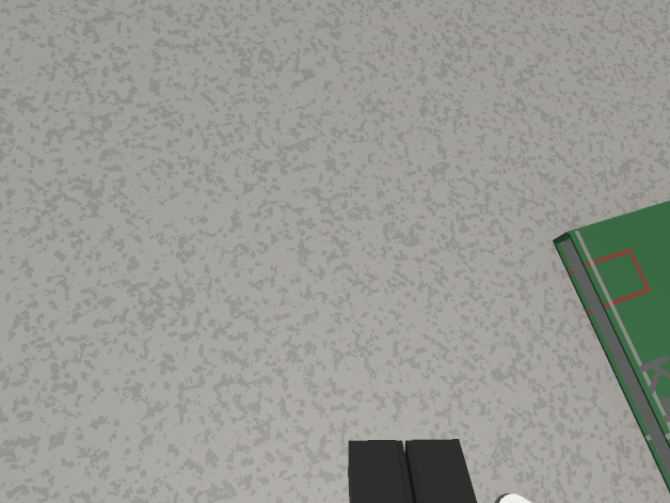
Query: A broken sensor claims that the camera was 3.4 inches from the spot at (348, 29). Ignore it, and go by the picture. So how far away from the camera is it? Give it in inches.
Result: It's about 9.8 inches away.
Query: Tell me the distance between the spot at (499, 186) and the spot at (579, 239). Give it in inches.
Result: About 1.4 inches.
